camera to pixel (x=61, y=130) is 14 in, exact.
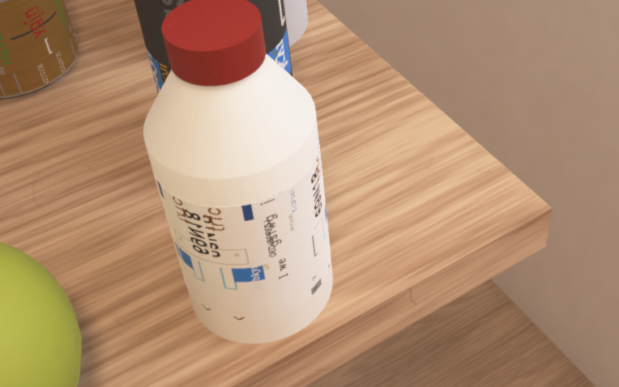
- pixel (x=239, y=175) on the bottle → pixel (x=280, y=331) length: 2.8 in
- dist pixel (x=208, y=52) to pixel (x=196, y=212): 1.9 in
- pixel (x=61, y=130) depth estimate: 14 in
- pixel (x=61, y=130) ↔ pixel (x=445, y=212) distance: 6.4 in
